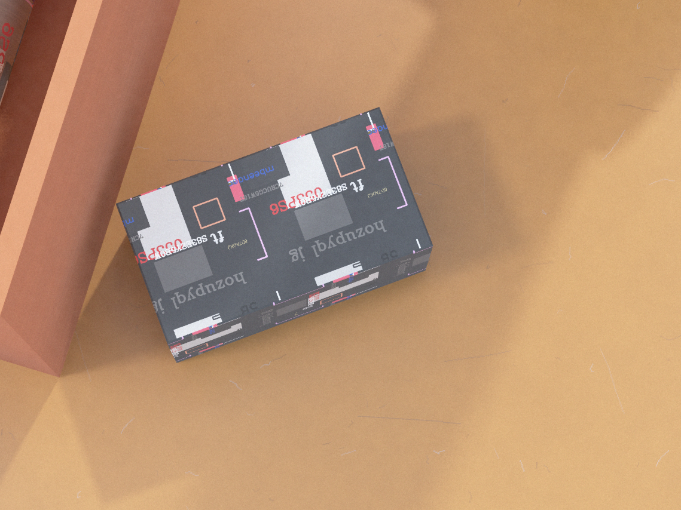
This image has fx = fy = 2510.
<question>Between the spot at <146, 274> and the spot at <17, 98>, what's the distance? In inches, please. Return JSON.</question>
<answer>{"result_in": 5.3}</answer>
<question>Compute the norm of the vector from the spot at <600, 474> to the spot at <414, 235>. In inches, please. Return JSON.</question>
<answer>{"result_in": 5.9}</answer>
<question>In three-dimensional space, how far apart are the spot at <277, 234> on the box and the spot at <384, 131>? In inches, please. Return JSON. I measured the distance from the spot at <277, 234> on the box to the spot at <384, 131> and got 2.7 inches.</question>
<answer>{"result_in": 2.7}</answer>
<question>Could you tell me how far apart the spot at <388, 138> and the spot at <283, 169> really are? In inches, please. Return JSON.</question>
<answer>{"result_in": 2}</answer>
